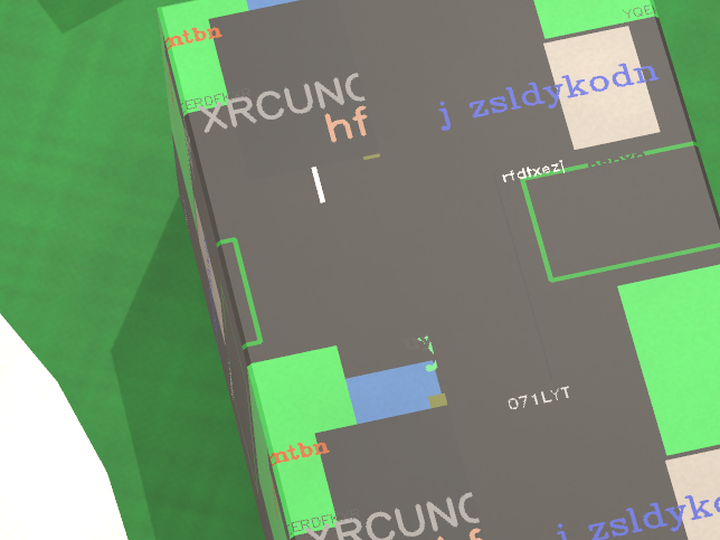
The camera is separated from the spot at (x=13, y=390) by 110.9 centimetres.
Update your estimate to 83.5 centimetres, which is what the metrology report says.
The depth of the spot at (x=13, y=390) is 83.5 centimetres.
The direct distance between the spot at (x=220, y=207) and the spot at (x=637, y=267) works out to 5.6 centimetres.
